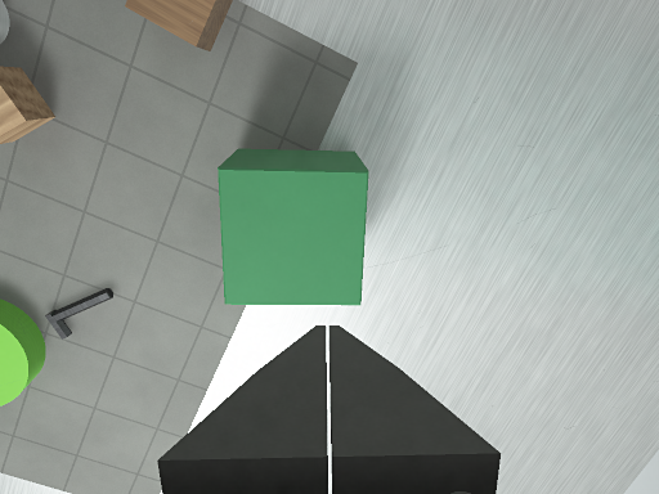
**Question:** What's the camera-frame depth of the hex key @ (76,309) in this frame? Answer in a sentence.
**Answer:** Measured from the camera, the hex key @ (76,309) is 27.3 centimetres away.

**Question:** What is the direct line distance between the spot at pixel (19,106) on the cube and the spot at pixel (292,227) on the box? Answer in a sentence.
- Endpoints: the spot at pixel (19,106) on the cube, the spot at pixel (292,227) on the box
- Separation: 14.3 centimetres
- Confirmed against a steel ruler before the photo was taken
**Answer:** From the spot at pixel (19,106) on the cube to the spot at pixel (292,227) on the box it is 14.3 centimetres.

